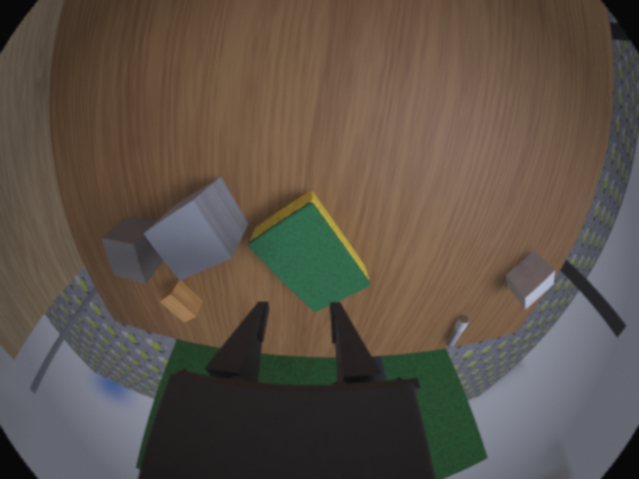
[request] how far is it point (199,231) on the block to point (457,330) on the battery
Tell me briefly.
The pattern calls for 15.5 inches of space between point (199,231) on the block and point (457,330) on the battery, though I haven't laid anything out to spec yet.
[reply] Straight line: 14.7 inches.
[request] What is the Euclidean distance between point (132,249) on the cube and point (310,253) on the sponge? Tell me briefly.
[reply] Approximately 6.5 inches.
